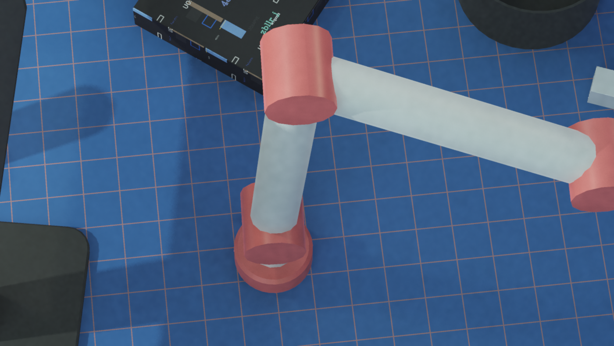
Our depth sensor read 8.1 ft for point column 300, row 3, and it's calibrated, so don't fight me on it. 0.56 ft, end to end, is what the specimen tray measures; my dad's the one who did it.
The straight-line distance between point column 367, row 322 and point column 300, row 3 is 1.2 ft.
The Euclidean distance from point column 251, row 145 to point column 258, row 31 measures 0.4 ft.
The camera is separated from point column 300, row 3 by 8.1 ft.
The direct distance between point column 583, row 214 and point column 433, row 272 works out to 0.6 ft.
